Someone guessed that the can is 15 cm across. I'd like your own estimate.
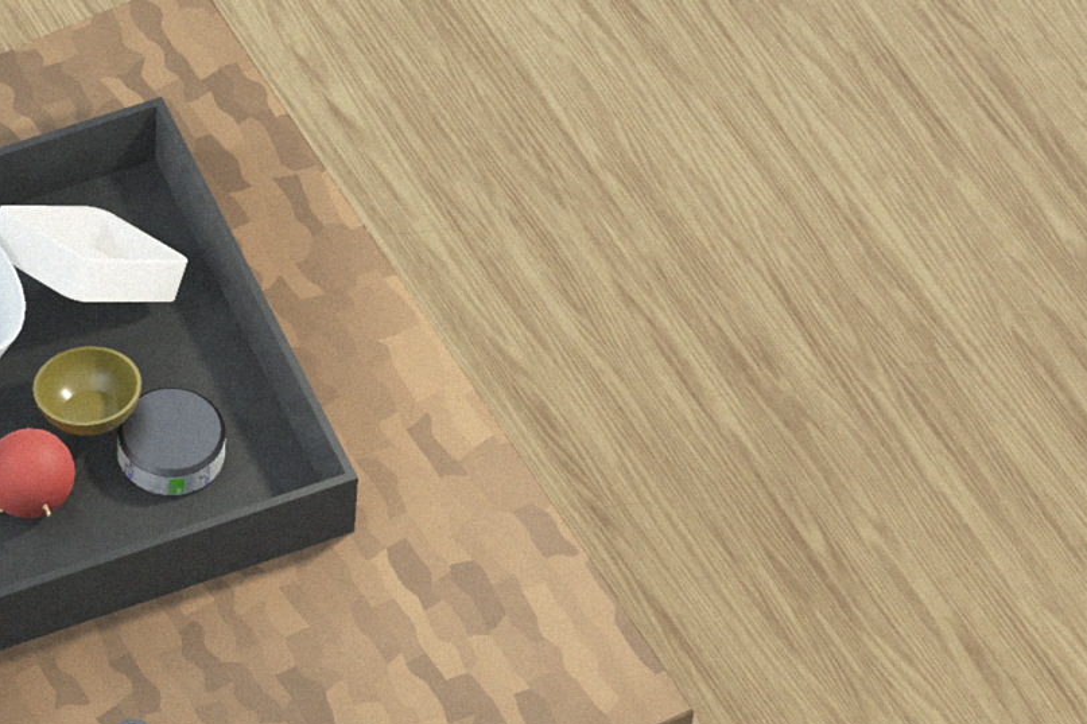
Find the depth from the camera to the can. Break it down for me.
Actual size ≈ 8.3 cm
Opposite edges: (117, 441), (224, 441)
Size in the image = 224 - 117 = 107 px
Focal length ≈ 7020 px
Depth = focal length × actual size / size in the image = 7020 × 8.3 / 107 = 544.5 cm
